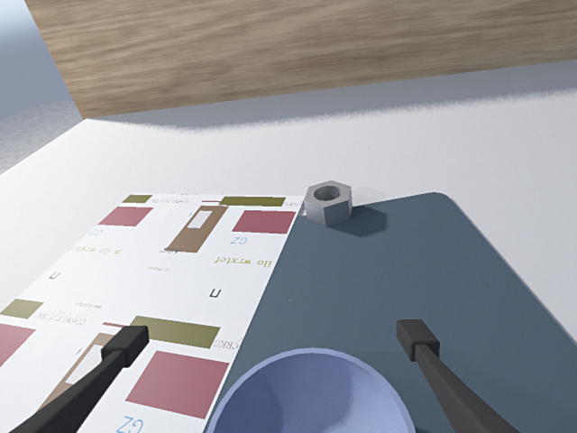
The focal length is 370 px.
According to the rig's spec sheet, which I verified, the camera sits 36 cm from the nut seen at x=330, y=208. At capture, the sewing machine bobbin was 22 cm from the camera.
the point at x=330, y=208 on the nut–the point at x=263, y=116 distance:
36.8 cm
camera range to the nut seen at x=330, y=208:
36 cm
